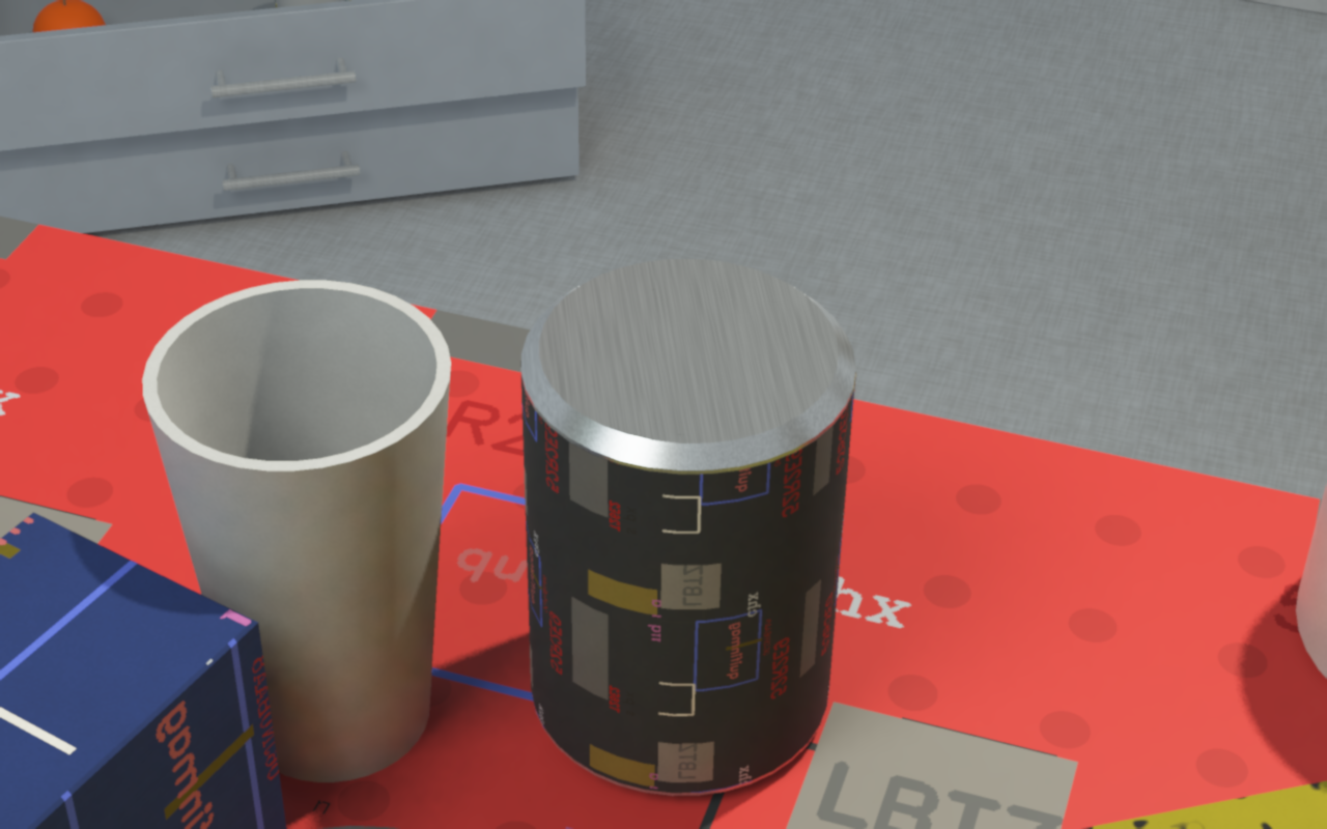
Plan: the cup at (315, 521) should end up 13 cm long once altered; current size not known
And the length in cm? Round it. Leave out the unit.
12
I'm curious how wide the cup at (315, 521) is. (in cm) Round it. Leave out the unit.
6
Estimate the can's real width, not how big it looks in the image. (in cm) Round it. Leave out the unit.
7
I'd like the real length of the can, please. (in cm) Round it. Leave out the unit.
13
